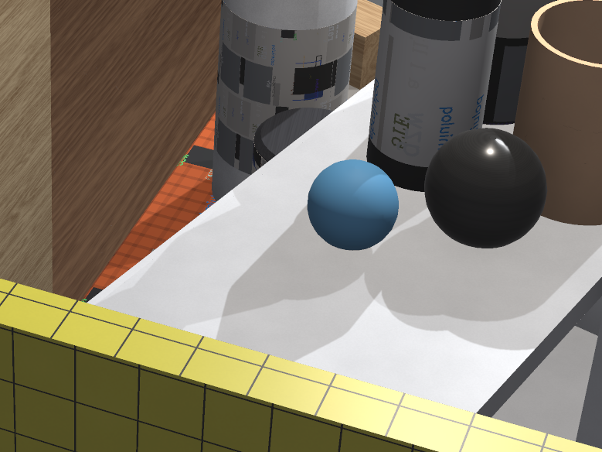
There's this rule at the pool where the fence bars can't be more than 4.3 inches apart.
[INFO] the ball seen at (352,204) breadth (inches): 1.6
